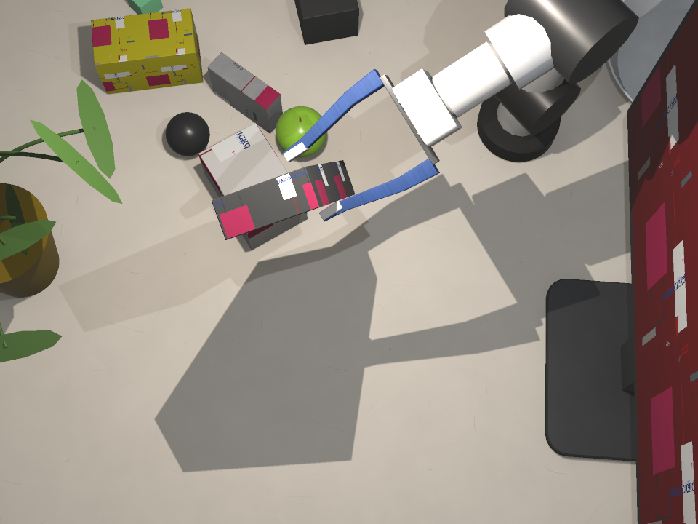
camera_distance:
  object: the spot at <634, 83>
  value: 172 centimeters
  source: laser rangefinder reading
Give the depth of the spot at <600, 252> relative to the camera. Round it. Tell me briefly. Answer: It's 162 centimeters away.
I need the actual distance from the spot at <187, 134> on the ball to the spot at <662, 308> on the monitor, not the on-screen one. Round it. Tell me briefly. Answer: It comes to 81 centimeters.
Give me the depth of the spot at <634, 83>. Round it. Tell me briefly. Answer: The stated value is 172 centimeters.
